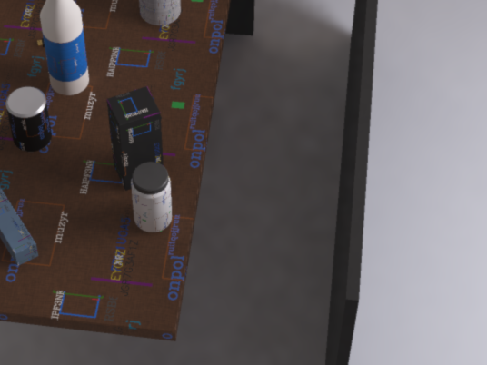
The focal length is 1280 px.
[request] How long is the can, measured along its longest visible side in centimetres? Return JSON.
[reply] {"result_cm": 12}
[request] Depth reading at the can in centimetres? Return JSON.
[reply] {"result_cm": 232}
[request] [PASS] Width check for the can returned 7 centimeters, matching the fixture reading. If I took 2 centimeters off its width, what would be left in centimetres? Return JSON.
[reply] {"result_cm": 5}
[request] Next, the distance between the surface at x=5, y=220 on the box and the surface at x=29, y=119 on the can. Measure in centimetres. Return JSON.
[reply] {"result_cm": 19}
